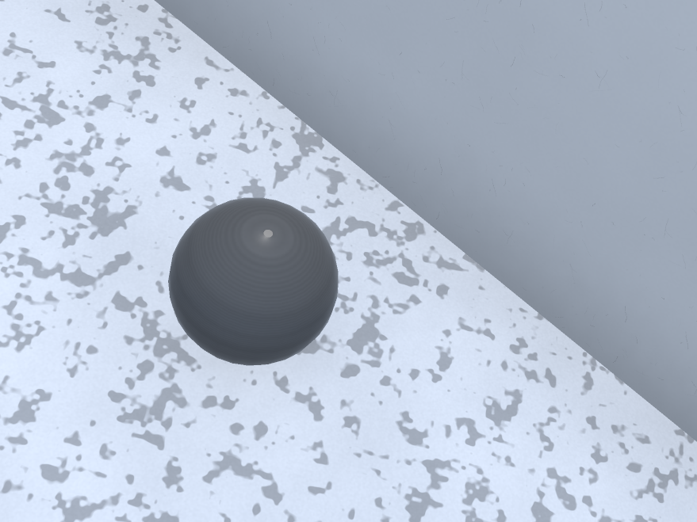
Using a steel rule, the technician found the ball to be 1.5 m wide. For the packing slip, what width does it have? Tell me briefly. About 1.5 in, going by the photo. Is 1.5 m a typo?
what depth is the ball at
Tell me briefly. The camera is 9.7 in from the ball.
